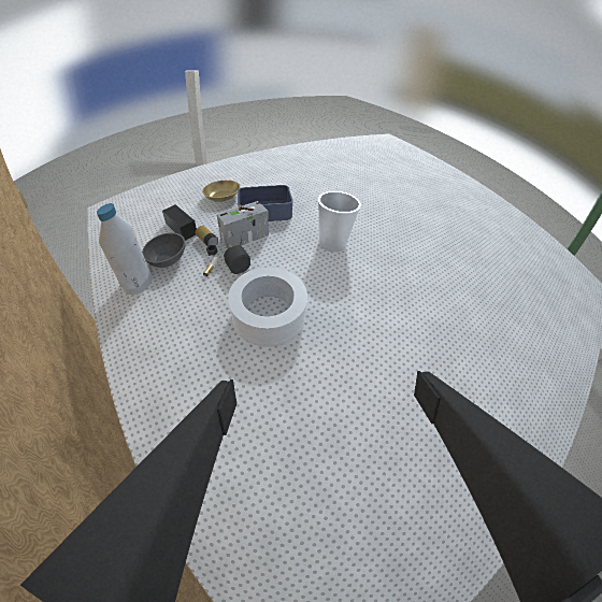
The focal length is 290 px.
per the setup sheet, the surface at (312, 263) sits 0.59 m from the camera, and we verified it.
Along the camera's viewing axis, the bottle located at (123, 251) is 0.43 m out.
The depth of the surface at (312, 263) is 0.59 m.
